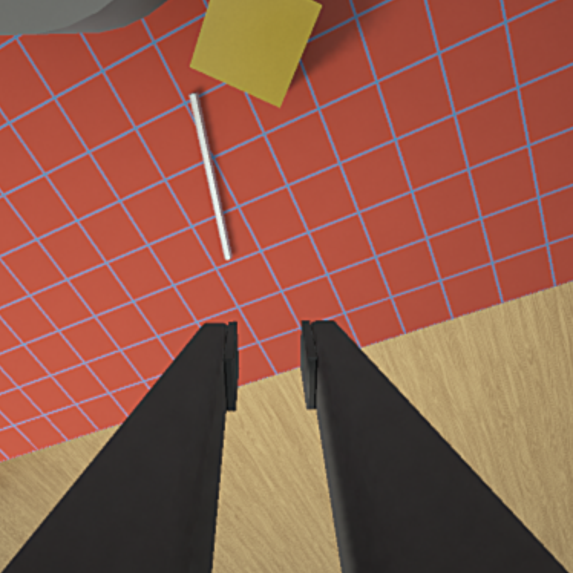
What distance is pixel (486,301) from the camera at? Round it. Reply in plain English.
Approximately 0.22 m.
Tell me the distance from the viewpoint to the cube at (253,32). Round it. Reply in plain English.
Estimated at 0.14 m.
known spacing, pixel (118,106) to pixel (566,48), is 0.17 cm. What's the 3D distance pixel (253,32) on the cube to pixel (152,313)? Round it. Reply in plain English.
My estimate is 0.14 m.
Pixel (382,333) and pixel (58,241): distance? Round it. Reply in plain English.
Just about 0.16 m.
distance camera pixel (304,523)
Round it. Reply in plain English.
The depth is 1.62 m.
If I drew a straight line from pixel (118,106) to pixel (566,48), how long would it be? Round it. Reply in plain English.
I think there's been a mix-up: it looks like 0.17 m, not 0.17 cm.
